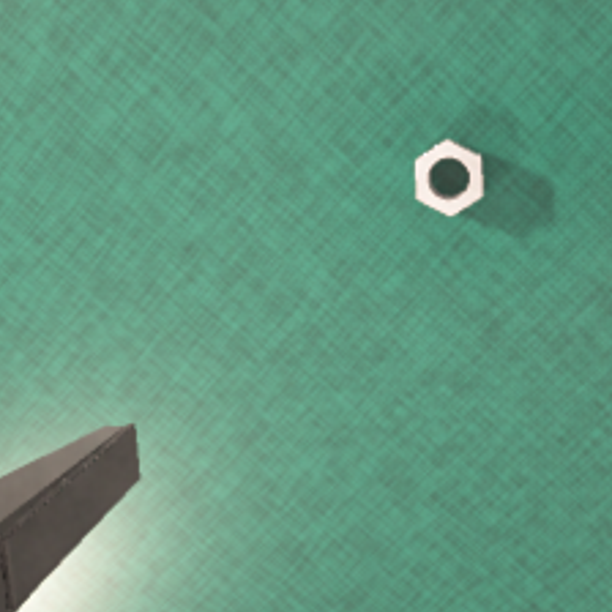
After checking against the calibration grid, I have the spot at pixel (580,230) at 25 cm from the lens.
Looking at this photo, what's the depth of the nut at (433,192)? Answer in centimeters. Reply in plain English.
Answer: Depth: 24.8 cm.
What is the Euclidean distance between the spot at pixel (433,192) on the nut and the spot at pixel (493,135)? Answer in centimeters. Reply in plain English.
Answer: 2.7 cm
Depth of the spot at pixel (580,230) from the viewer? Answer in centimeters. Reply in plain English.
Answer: 25 cm, as you mentioned.
